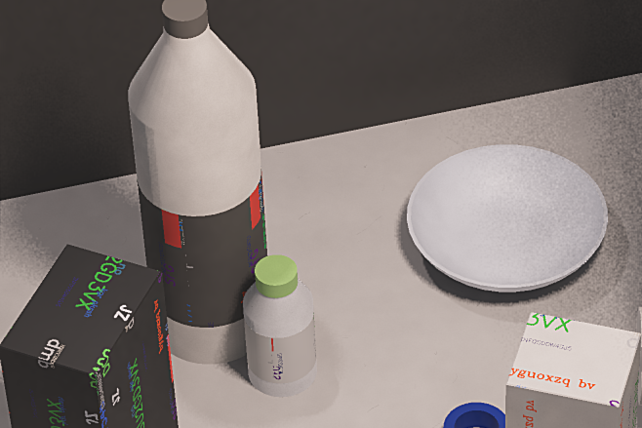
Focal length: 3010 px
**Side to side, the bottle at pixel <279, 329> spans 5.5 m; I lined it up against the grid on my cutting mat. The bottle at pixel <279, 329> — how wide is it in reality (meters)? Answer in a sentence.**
Roughly 0.05 m. The 5.5 m figure must have the wrong number or unit.

